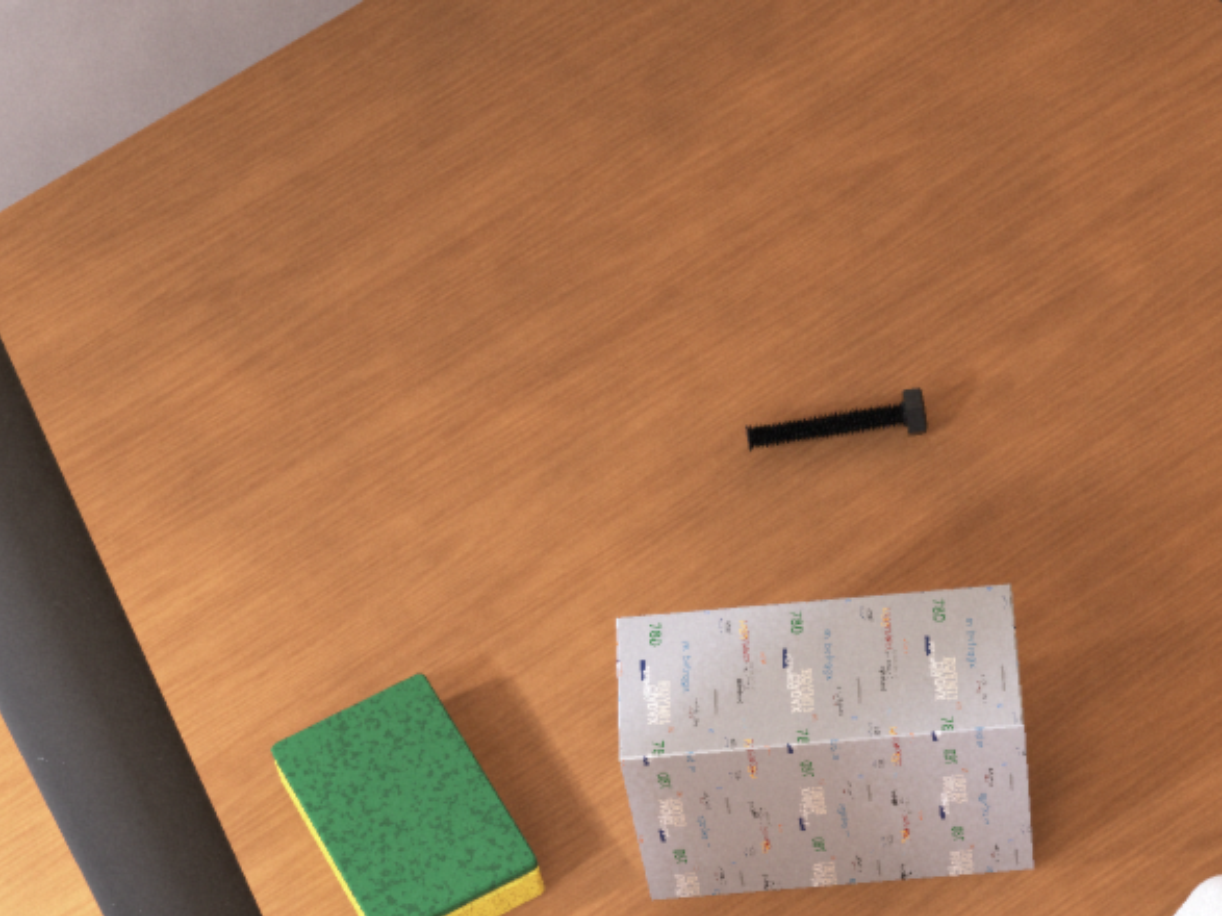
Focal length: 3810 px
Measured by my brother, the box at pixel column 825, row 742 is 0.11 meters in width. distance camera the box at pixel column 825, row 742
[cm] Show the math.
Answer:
Real size = 11.0 cm, as given
Edges: (622, 759), (1022, 726)
Apparent size = √((1022 − 622)² + (759 − 726)²) = 401 px
Depth = focal length × real size ÷ apparent size = 3810 × 11.0 ÷ 401 = 104.5 cm
